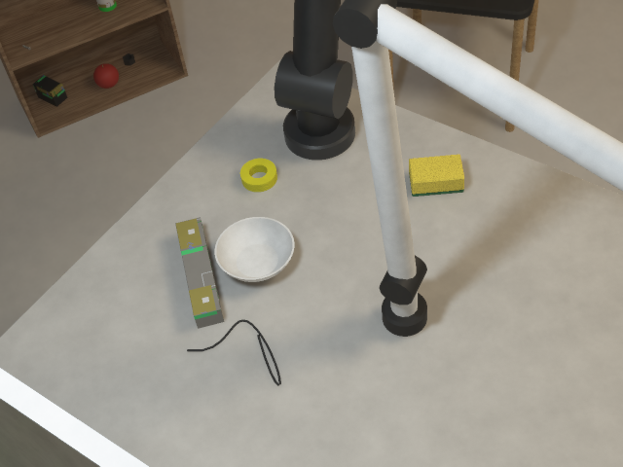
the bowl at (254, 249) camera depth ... 1.62 meters
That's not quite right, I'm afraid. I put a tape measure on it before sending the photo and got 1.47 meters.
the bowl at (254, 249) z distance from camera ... 1.47 meters
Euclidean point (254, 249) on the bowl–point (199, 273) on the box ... 0.1 meters
